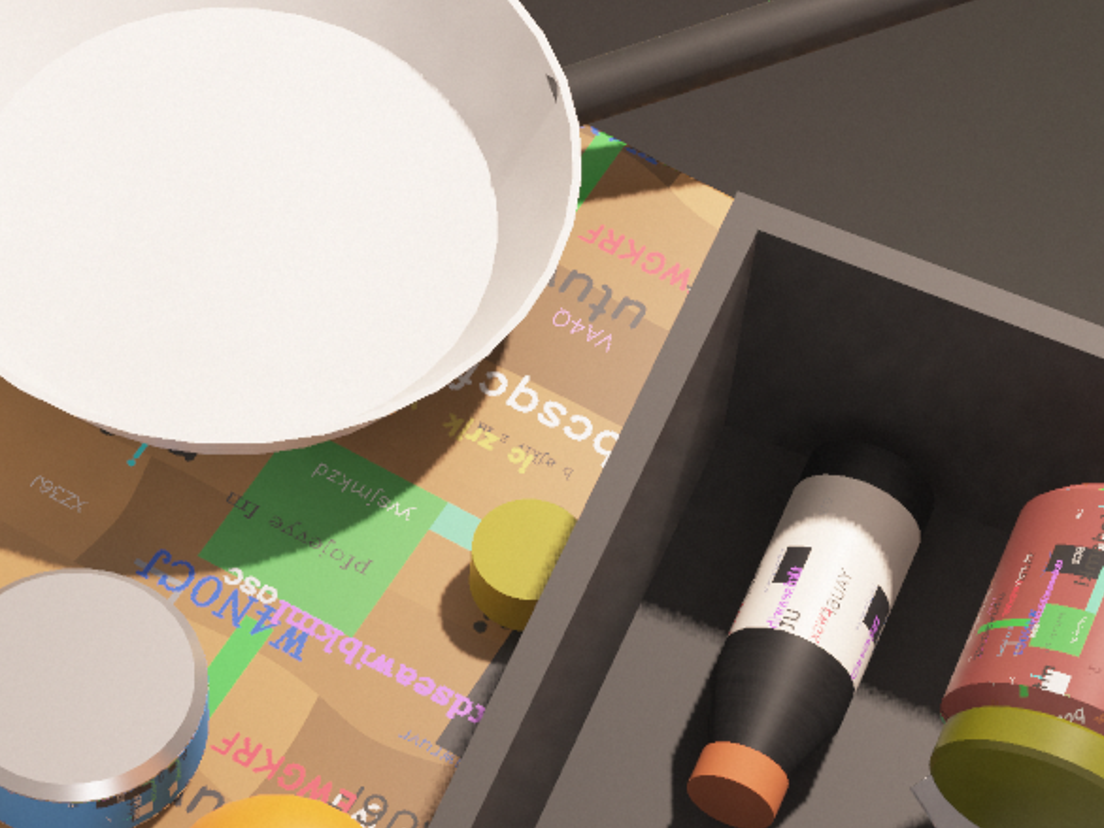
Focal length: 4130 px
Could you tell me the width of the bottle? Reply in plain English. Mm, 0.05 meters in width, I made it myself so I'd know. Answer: 0.05 meters wide.
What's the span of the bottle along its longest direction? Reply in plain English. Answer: 0.15 meters.
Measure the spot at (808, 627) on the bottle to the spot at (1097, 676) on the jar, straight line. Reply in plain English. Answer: It comes to 0.15 meters.
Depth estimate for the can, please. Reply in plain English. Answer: That's 1.44 meters.
